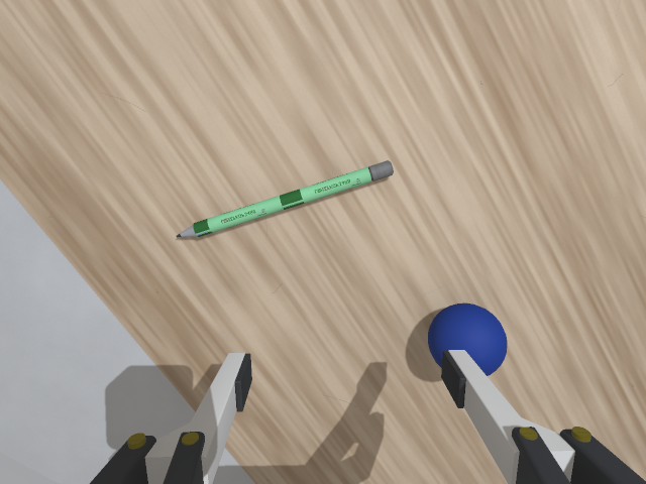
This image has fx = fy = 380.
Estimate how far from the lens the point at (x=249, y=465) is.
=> The distance from the camera to the point at (x=249, y=465) is 246 mm.
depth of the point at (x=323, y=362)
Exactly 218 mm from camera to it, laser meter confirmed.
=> The camera sees the point at (x=323, y=362) at a depth of 218 mm.
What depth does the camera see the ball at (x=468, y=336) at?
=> The depth of the ball at (x=468, y=336) is 178 mm.
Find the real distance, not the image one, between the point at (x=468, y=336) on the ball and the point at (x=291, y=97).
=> Measured point to point, the point at (x=468, y=336) on the ball and the point at (x=291, y=97) are 141 mm apart.
